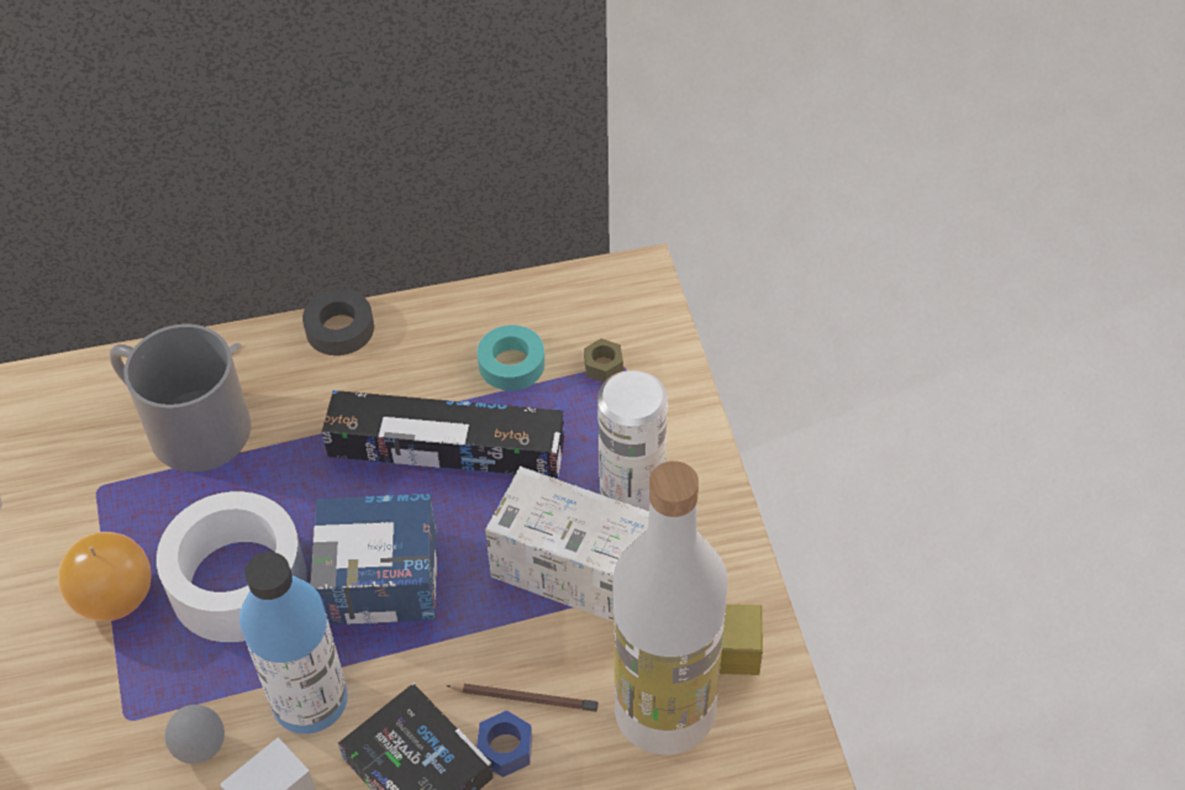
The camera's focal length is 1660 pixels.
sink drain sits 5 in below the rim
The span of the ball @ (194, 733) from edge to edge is 1.6 in.
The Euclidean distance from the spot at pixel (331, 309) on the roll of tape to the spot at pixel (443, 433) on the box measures 7.7 in.
